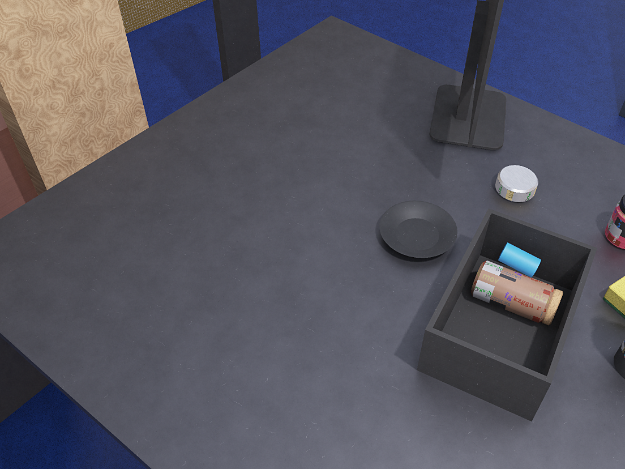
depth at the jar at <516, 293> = 1139 millimetres
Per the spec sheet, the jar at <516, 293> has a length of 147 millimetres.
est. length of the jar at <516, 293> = 147 millimetres
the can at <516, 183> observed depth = 1370 millimetres
